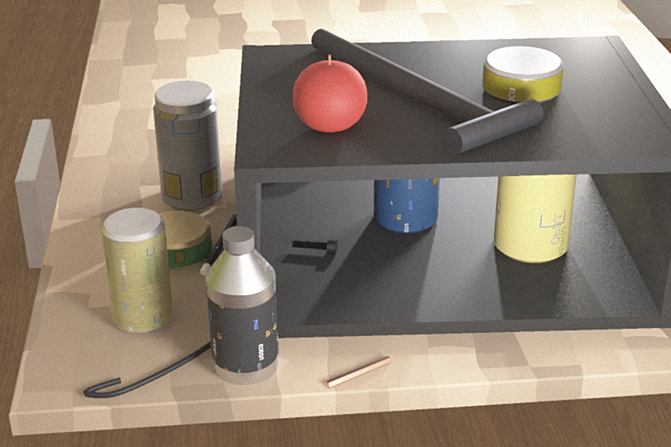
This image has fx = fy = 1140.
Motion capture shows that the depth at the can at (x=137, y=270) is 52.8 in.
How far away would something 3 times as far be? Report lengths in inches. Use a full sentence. That comes to 158.4 in.
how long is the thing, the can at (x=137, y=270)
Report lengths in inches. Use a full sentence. Along its longest axis, the can at (x=137, y=270) measures 6 in.
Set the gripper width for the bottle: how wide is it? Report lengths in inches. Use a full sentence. The bottle has a width of 3 in.
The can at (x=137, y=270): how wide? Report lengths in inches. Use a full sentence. The can at (x=137, y=270) measures 2.9 in across.
